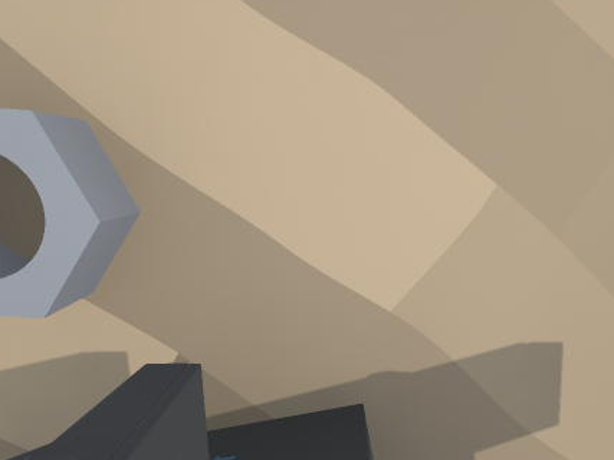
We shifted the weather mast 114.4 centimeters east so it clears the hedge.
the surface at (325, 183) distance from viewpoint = 11.7 centimeters
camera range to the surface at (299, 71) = 11.5 centimeters
